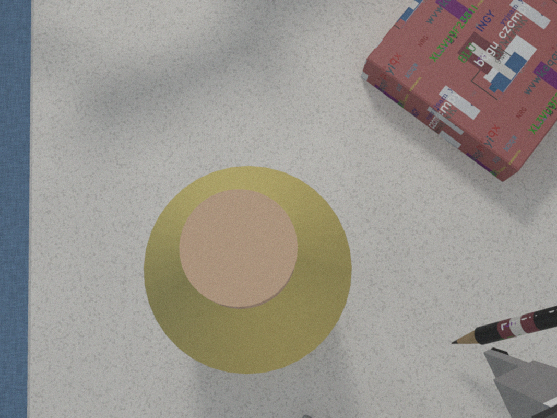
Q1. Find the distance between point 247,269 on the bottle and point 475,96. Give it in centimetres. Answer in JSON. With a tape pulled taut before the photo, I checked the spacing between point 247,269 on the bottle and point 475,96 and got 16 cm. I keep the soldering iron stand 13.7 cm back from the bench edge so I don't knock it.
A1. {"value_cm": 16}

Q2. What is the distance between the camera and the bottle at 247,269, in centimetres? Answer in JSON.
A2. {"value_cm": 14.6}

